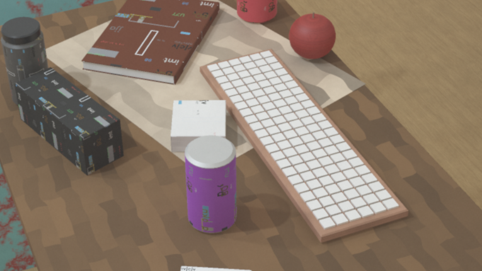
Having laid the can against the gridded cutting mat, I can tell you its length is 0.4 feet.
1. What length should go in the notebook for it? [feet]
0.4 feet
